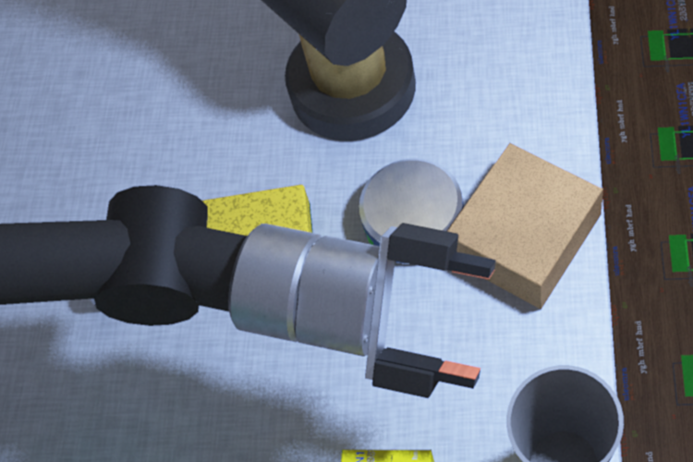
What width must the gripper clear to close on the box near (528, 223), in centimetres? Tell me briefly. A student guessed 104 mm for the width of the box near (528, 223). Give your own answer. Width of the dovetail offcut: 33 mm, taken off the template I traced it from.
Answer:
I'd say 9.5 cm.
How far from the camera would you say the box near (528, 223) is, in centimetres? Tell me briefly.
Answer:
The box near (528, 223) sits about 98 cm away.
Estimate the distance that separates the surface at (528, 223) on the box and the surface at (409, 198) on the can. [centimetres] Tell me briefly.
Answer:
I get 10.2 cm.
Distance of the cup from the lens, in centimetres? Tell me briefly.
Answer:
It's roughly 93 cm from the lens.
